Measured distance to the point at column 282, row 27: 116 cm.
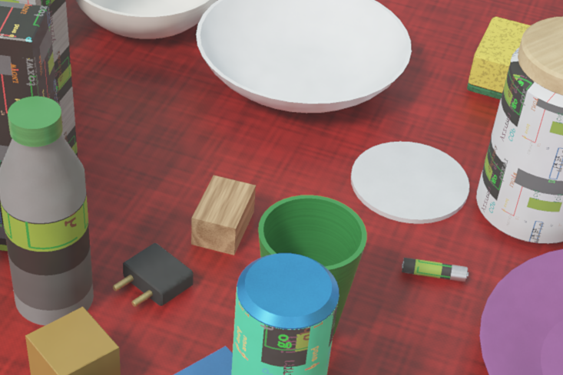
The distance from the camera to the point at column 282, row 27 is 116 cm.
